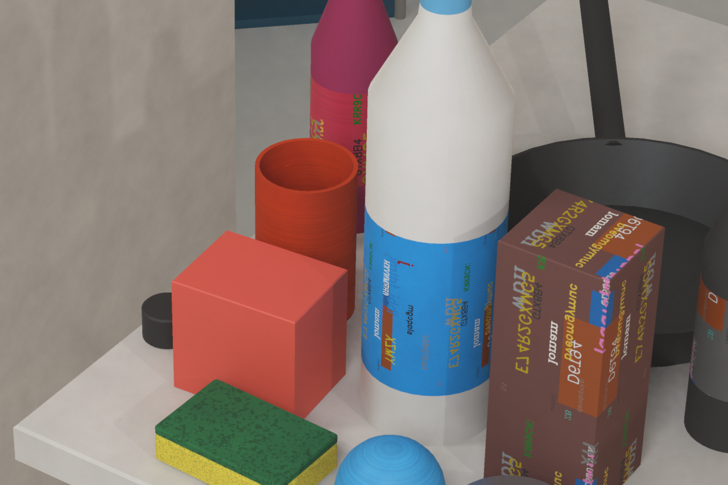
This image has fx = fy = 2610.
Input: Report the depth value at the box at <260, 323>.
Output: ~1.62 meters
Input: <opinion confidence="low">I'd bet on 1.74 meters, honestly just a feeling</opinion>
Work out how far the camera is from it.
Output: ~1.62 meters
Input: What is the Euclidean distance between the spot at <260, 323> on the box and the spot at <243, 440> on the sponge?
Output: ~0.08 meters
